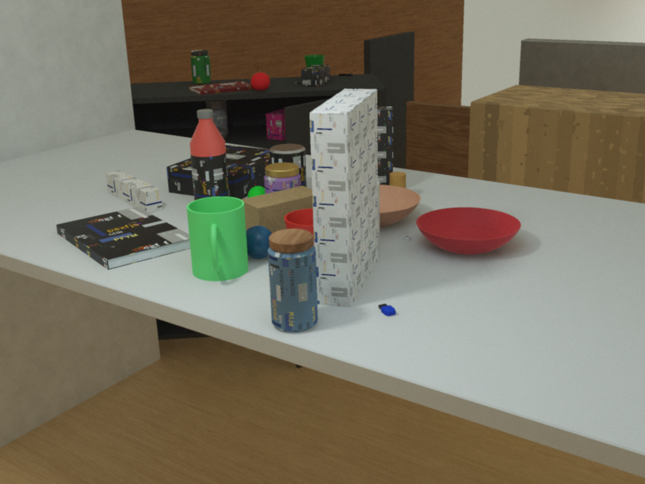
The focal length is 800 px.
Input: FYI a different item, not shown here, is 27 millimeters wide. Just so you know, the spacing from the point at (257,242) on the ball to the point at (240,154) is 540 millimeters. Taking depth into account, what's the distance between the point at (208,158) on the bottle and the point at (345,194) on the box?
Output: 511 millimeters.
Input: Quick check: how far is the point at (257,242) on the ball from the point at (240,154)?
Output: 540 millimeters.
